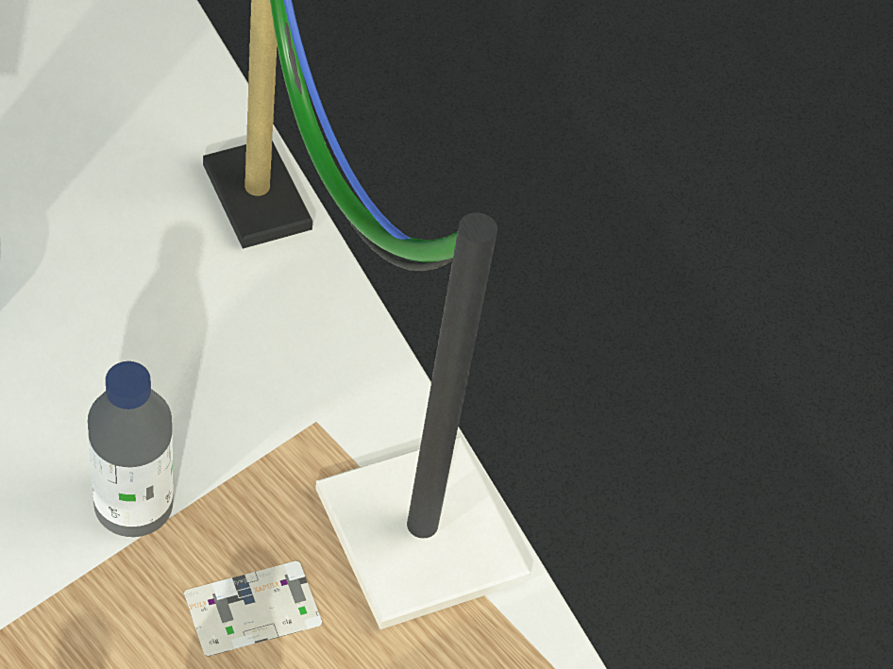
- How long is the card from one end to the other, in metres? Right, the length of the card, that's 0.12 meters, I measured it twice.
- 0.12 meters
